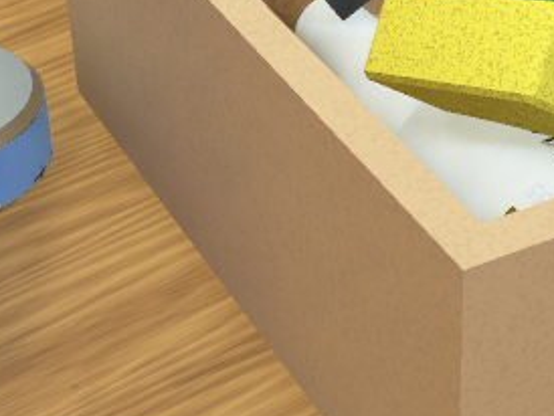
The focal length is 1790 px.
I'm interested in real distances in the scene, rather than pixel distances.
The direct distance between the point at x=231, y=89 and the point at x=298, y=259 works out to 57 millimeters.
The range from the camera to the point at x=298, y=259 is 550 millimeters.
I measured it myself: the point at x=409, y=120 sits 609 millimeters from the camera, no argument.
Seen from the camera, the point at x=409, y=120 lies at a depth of 609 millimeters.
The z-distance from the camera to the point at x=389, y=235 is 478 millimeters.
